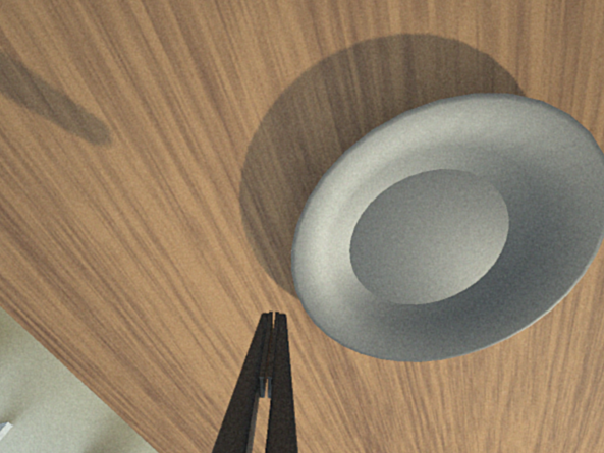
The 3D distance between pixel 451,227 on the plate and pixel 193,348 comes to 236 mm.
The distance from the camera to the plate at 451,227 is 181 mm.
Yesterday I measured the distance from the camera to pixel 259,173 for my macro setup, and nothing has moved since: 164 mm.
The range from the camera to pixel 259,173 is 164 mm.
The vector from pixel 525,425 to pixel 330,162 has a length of 364 mm.
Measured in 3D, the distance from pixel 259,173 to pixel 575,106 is 184 mm.
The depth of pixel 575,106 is 152 mm.
